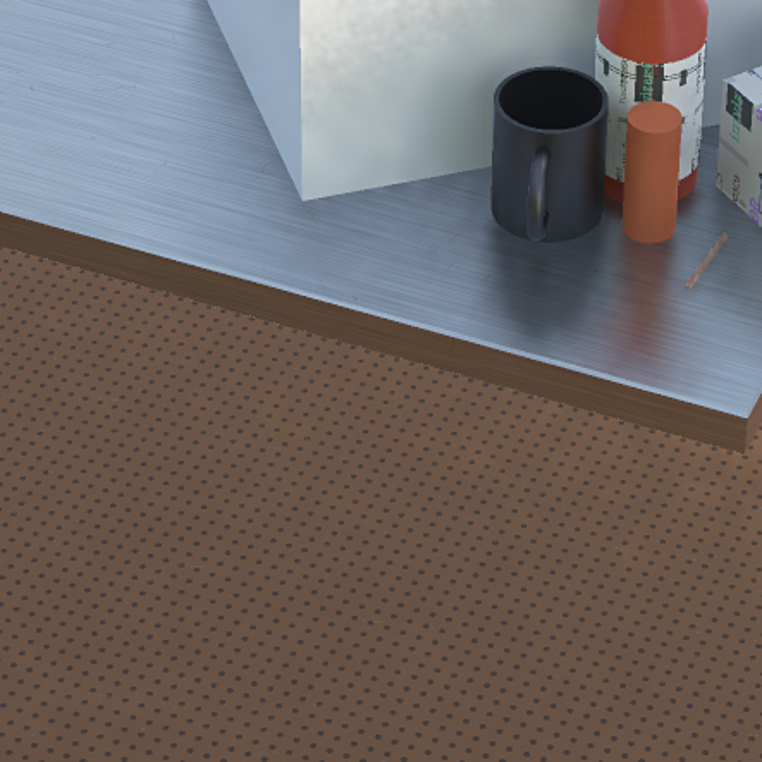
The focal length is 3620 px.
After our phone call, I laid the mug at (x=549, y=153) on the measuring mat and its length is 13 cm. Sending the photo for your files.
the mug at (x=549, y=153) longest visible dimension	13 cm
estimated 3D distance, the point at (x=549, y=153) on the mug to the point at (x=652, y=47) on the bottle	11 cm
